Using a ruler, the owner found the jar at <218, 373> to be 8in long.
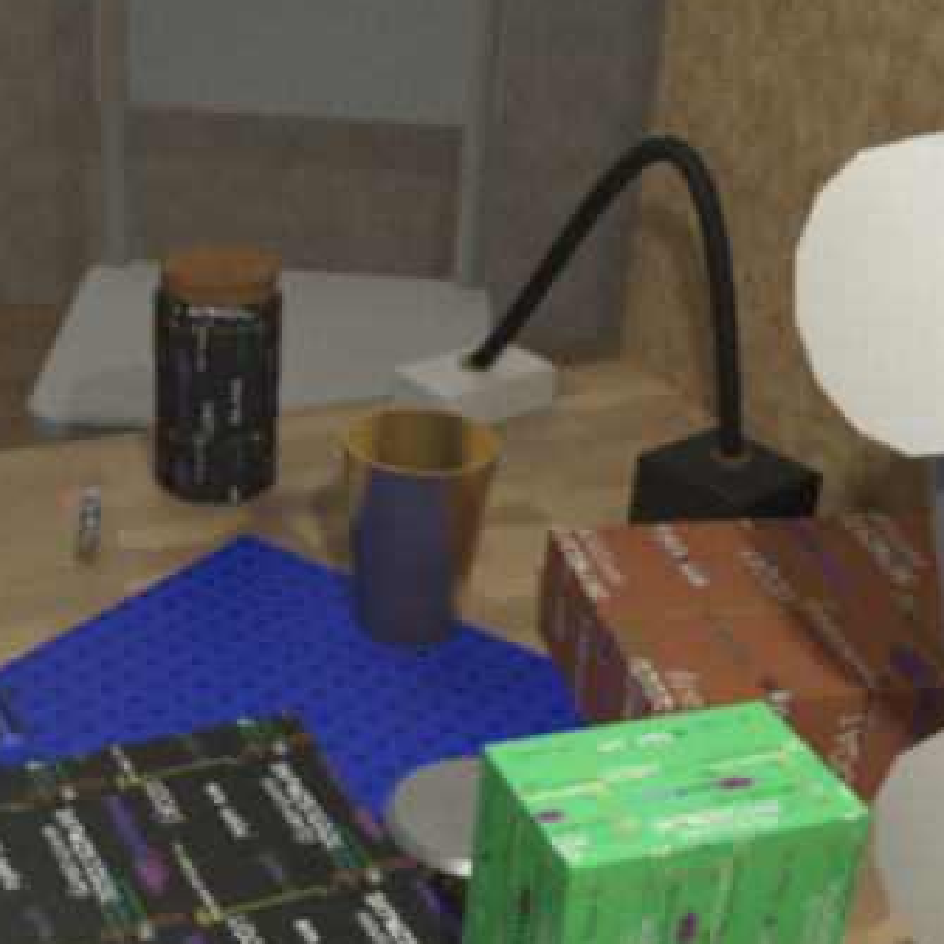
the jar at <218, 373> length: 8in
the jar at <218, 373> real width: 4in
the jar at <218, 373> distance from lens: 57in
